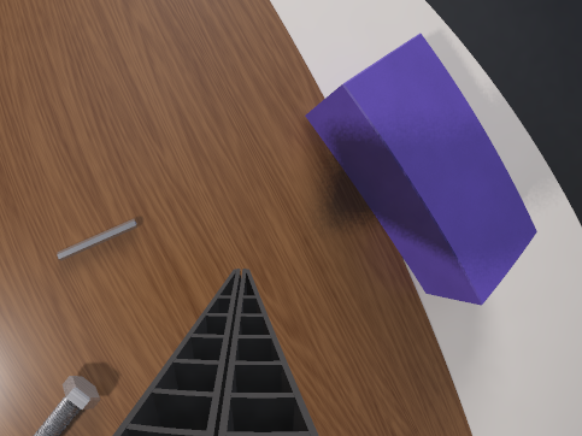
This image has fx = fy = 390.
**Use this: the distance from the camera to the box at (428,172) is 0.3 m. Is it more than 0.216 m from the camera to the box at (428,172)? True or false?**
True

